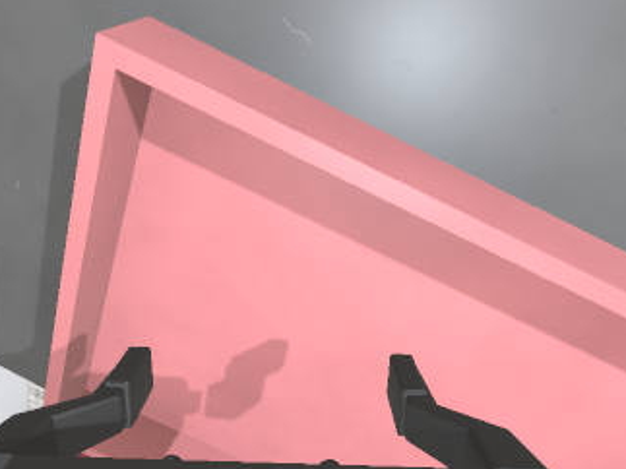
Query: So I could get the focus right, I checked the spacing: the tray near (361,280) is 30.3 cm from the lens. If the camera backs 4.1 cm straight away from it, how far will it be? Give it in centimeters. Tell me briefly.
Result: Going by the figure you gave, it's 34.4 cm.
